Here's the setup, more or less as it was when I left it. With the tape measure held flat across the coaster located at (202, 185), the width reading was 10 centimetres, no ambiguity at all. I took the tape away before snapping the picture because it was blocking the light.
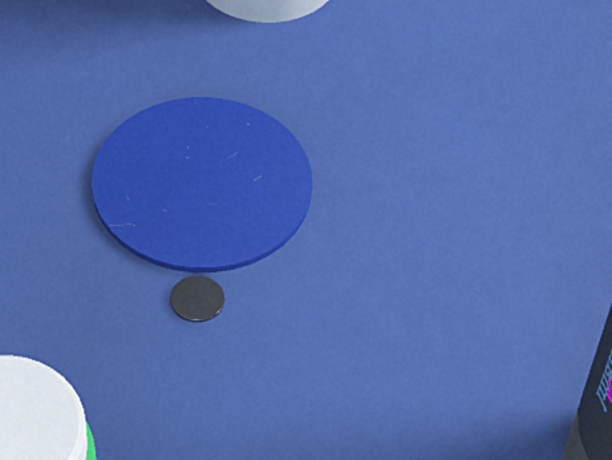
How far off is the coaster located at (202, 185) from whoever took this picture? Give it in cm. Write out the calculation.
Real span ≈ 10.0 cm (from the question)
Edges: (92, 184), (311, 184)
Span in pixels = 311 - 92 = 219 px
Focal length ≈ 1750 px
Distance from the camera = focal length · real span / span in pixels = 1750 · 10.0 / 219 = 79.9 cm
